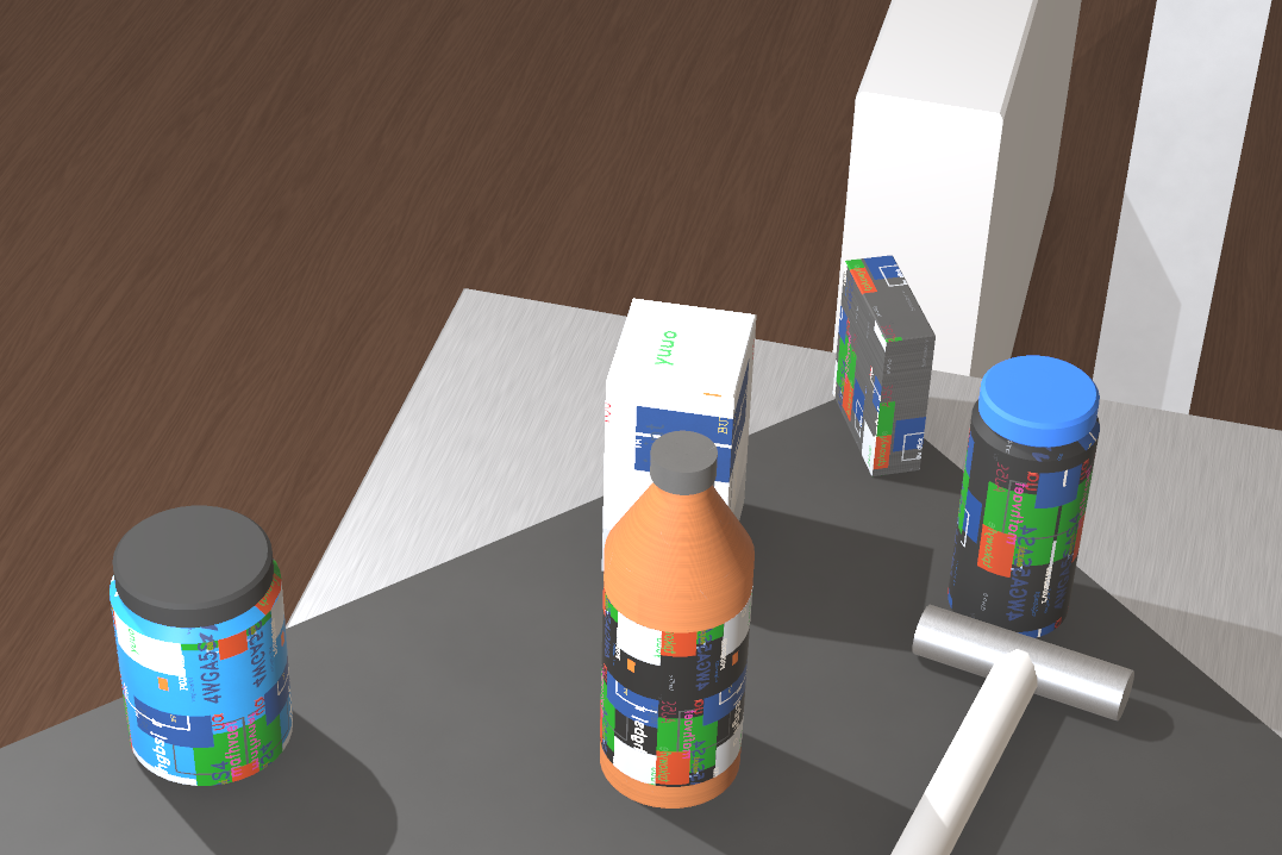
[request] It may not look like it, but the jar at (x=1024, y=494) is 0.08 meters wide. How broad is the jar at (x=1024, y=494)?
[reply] 0.08 meters.
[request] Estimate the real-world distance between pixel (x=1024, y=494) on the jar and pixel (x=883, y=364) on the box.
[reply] Roughly 0.19 meters.
